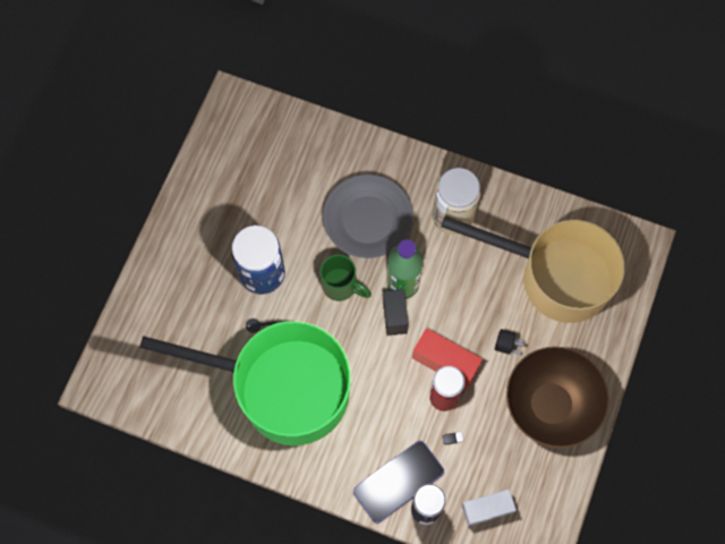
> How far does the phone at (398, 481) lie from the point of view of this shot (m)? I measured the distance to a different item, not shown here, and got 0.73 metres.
1.93
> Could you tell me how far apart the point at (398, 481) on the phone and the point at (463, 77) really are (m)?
1.46
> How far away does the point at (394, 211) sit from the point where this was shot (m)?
2.1
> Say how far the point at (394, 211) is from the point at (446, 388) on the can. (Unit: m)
0.4
